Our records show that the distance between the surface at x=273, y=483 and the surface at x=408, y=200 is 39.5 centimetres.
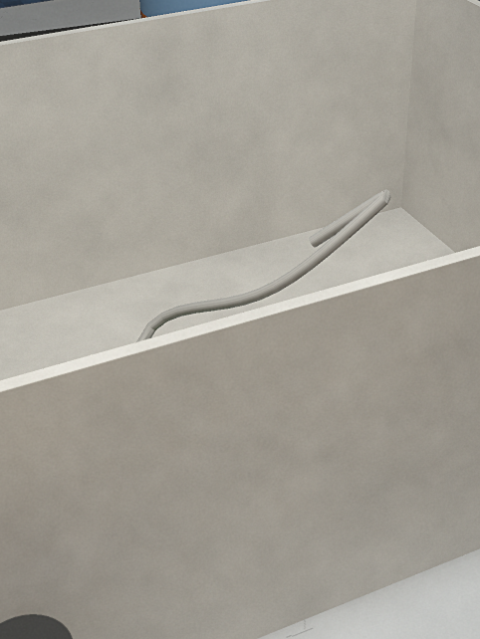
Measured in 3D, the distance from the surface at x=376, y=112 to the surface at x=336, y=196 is 6.6 centimetres.
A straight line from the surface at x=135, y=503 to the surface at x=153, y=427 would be 3.5 centimetres long.
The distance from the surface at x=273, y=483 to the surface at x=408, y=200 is 39.5 centimetres.
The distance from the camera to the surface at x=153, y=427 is 35.8 centimetres.
